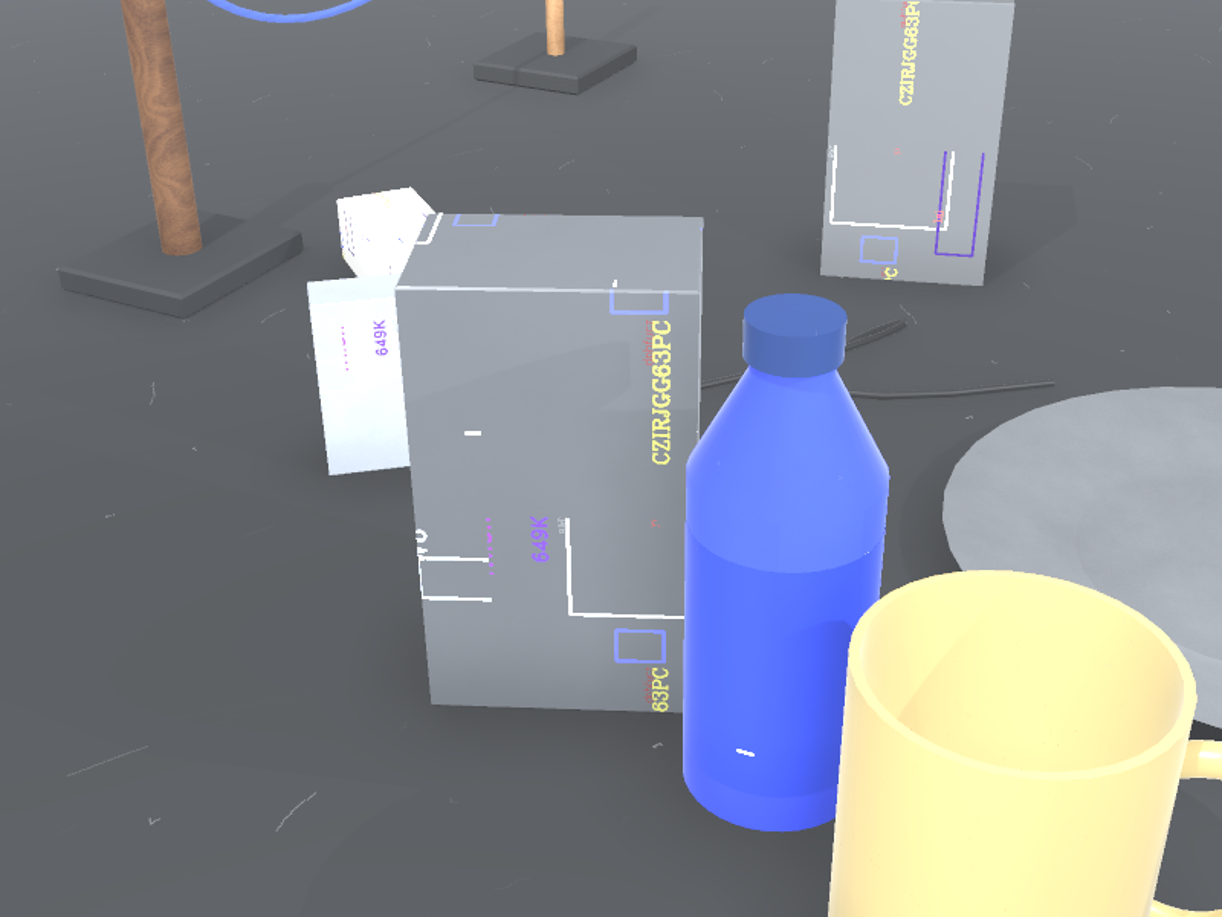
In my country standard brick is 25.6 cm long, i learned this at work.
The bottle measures 6 cm across.
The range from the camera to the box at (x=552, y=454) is 52.4 cm.
